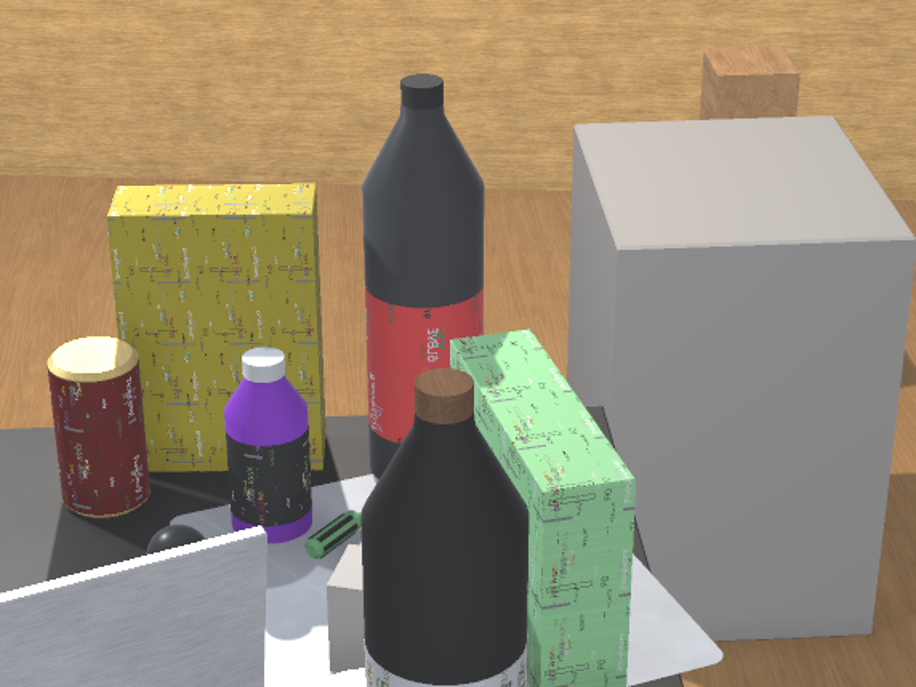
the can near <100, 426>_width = 0.06 m
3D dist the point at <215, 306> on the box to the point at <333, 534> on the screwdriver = 0.19 m
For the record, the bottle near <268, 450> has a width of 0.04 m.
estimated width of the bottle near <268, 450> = 0.04 m
